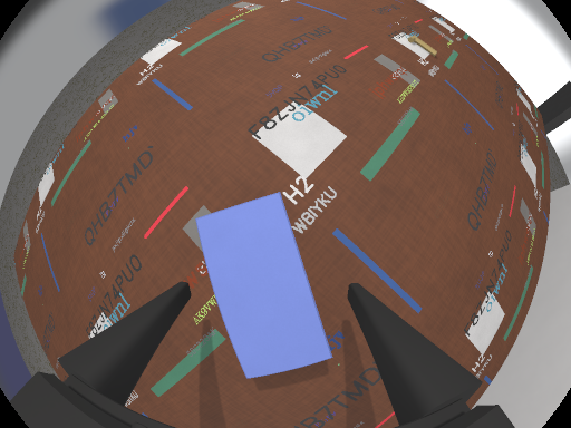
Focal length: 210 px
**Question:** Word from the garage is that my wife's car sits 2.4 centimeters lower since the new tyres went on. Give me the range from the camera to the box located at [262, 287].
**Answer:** 9.4 centimeters.

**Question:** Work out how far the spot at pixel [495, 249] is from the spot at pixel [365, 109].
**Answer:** 17.5 centimeters.

